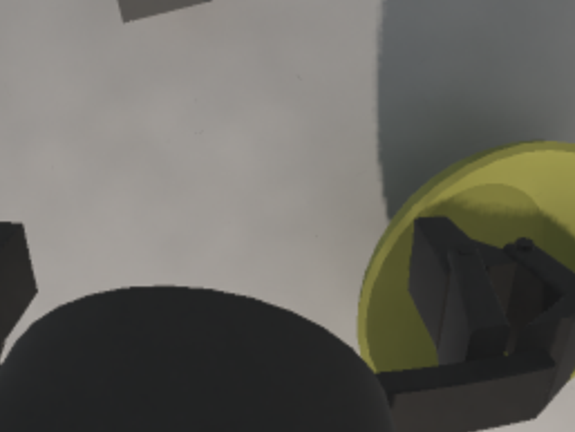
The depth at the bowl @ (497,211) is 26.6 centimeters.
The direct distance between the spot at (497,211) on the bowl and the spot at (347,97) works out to 10.1 centimeters.
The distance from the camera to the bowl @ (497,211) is 26.6 centimeters.
